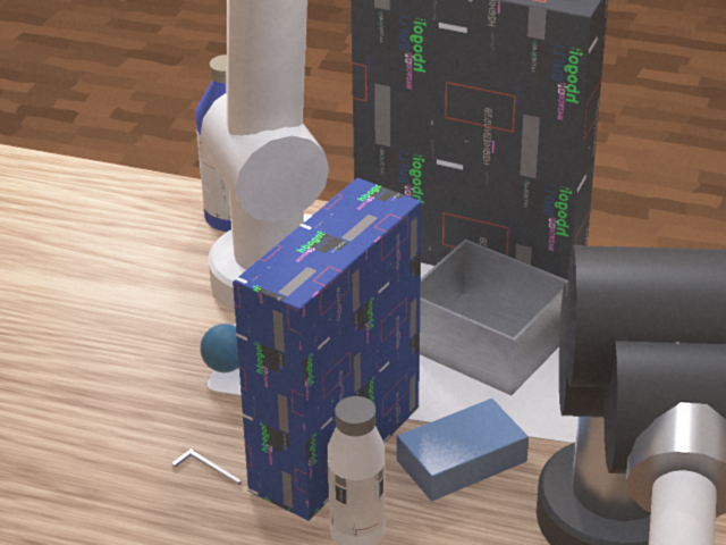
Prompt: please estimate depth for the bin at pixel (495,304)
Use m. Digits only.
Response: 1.53

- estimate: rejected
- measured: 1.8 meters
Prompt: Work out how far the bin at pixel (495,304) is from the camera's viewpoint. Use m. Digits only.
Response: 1.8

